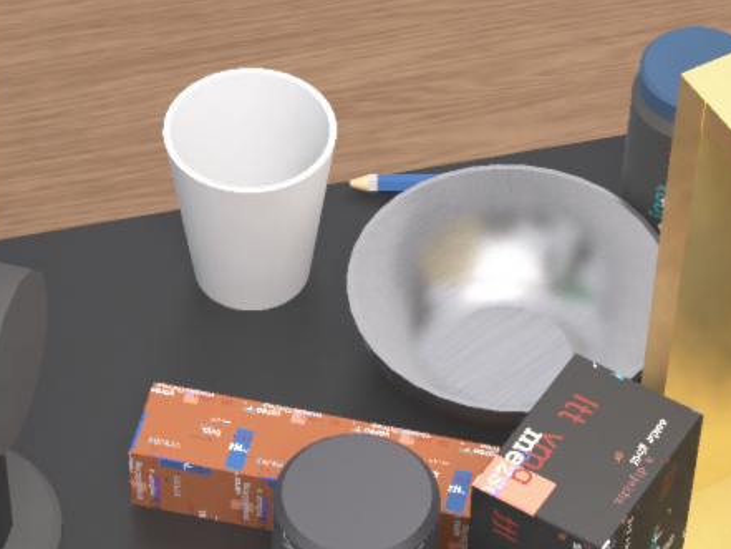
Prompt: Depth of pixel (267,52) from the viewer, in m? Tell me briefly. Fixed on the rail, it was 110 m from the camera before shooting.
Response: That 110 m doesn't fit this picture. I'd estimate 3.05 m.

